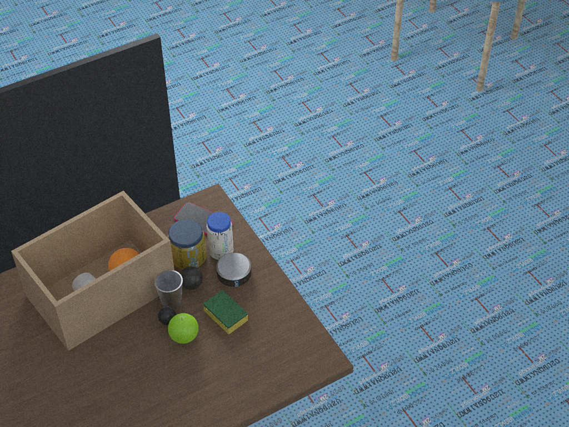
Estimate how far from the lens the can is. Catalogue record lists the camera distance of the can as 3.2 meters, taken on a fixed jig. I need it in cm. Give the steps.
Depth = 320.0 cm, as given
No estimate is needed, so the answer is 320.0 cm.
